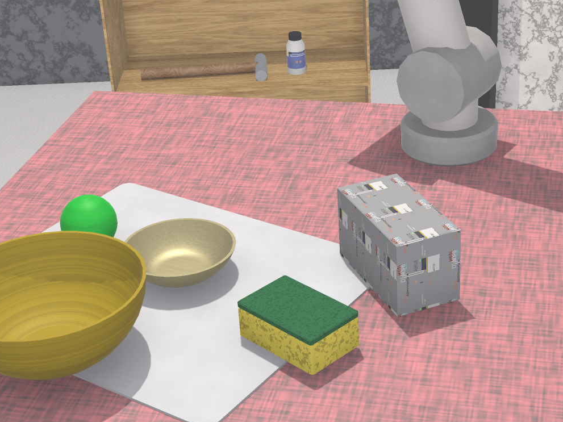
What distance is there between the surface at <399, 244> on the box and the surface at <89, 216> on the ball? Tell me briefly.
About 12.7 in, straight-line.
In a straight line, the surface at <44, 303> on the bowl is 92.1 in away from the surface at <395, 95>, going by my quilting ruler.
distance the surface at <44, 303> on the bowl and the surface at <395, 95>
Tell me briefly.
Using the given value, 92.1 in.
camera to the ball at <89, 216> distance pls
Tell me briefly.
The camera is 44.3 in from the ball at <89, 216>.
